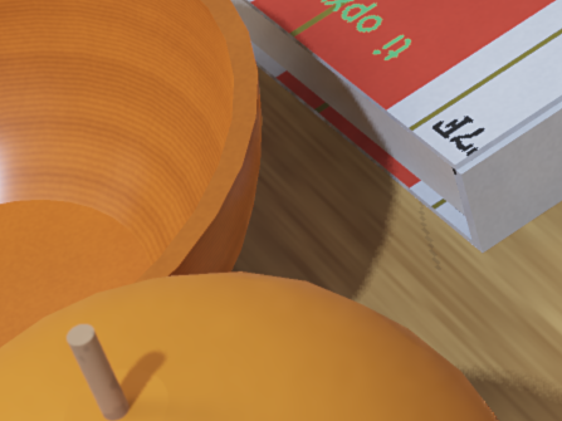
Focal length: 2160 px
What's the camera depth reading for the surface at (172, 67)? That's 29.1 cm.
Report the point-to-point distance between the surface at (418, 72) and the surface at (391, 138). About 1.2 cm, straight-line.
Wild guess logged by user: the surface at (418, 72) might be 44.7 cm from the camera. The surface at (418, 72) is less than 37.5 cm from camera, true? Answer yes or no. yes
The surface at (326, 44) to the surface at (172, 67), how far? Estimated: 2.1 cm.
